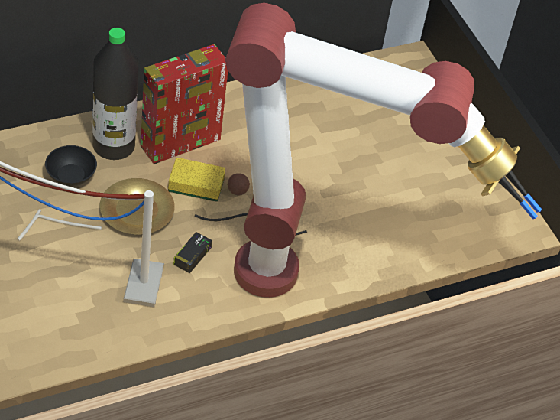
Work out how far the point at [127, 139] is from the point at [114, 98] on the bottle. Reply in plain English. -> Going straight from the point at [114, 98] on the bottle to the point at [127, 139] covers 0.13 m.
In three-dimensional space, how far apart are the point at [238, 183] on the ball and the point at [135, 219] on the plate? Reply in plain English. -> As the crow flies, the point at [238, 183] on the ball to the point at [135, 219] on the plate is 0.22 m.
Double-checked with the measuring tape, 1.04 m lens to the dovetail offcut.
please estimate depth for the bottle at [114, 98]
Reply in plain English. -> In camera coordinates, the bottle at [114, 98] has a depth of 2.84 m.
